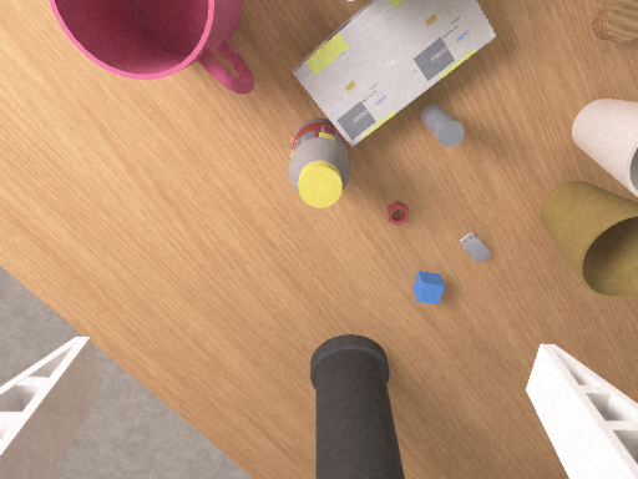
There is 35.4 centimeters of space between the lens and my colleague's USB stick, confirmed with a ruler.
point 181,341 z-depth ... 50.1 centimeters.
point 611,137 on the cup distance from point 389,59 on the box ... 17.4 centimeters.
